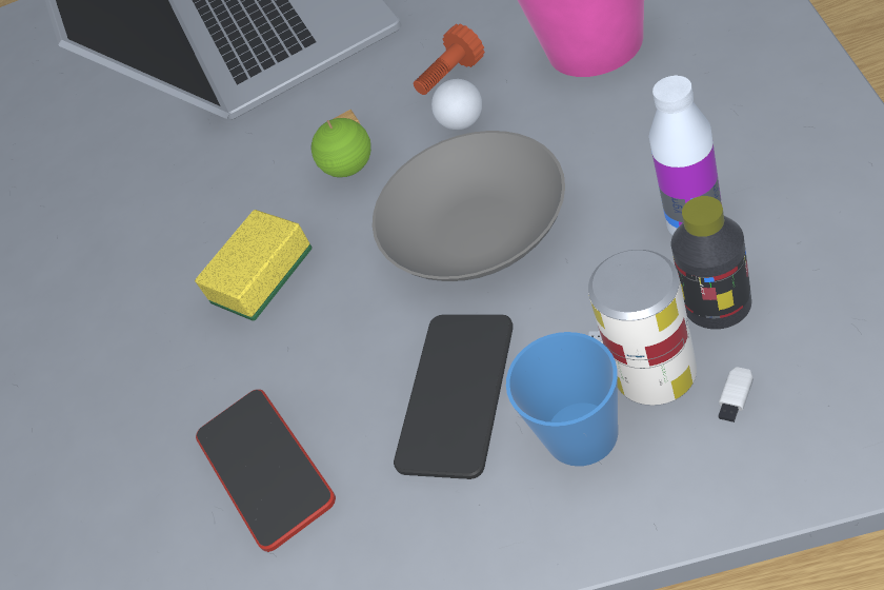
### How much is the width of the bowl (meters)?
Around 0.187 metres

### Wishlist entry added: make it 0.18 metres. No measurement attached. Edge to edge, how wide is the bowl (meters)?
Around 0.187 metres

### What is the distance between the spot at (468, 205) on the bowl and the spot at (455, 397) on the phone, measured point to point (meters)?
Around 0.227 metres

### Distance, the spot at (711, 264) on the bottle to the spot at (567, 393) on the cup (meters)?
Around 0.153 metres

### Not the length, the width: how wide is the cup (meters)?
Around 0.082 metres

